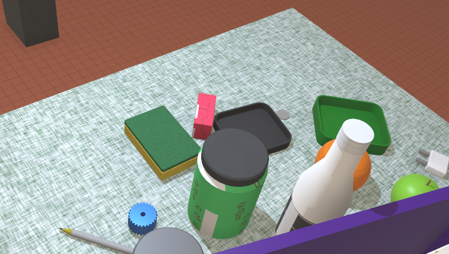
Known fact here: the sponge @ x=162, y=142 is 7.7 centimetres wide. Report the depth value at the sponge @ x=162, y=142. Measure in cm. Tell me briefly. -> The camera is 70.9 centimetres from the sponge @ x=162, y=142.
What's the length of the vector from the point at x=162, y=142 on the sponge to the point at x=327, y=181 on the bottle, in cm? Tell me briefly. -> 29.2 centimetres
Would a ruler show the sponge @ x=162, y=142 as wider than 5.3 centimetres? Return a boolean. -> True
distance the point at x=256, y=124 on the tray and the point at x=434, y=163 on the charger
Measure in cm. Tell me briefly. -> 30.9 centimetres
